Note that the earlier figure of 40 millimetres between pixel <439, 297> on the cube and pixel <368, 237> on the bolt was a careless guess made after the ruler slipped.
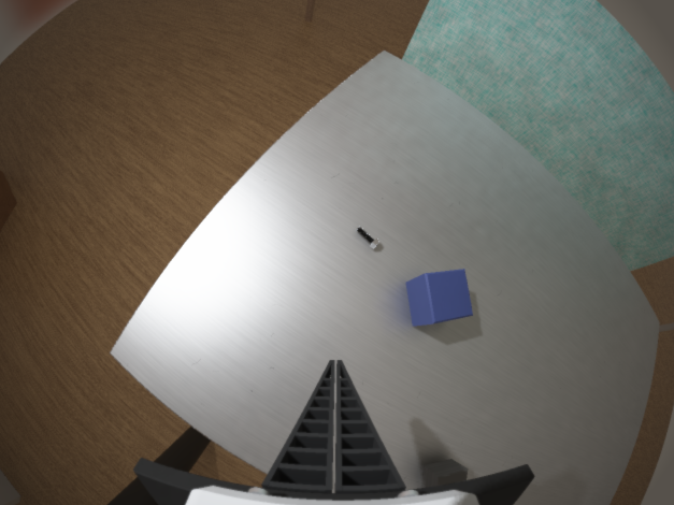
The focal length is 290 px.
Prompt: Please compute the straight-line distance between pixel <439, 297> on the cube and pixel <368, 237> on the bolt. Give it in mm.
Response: 85 millimetres.

